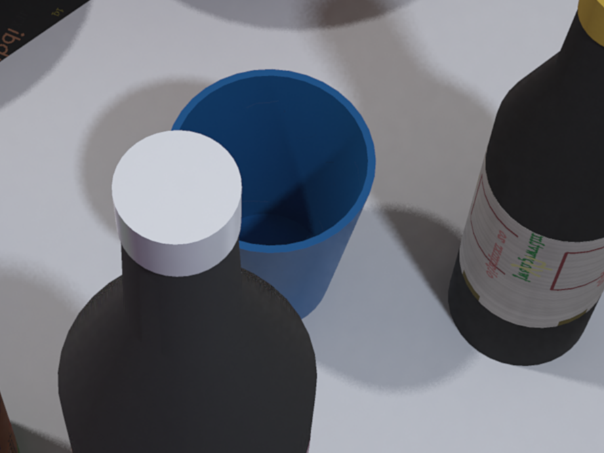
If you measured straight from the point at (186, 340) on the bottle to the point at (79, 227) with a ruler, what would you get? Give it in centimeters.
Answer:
29.9
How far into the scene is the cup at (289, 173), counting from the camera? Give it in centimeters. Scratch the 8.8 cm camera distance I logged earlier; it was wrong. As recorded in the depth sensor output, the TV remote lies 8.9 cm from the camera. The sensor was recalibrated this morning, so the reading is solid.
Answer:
68.8
